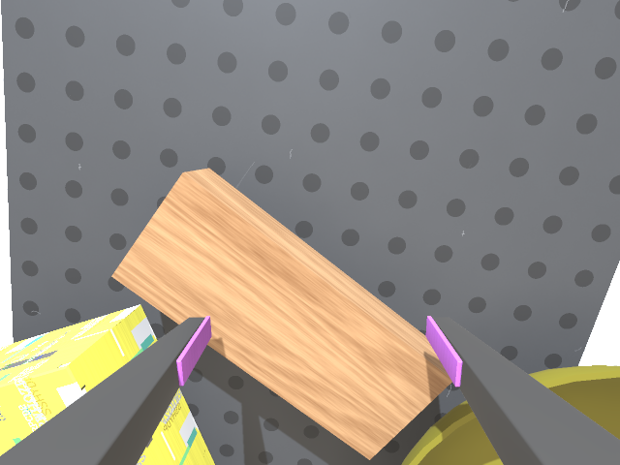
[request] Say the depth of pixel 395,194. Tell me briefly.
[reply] Looks like 6.6 in.
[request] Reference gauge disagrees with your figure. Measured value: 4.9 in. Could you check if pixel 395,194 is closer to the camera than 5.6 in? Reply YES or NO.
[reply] YES
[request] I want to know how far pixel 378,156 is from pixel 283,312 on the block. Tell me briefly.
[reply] Straight line: 2.4 in.
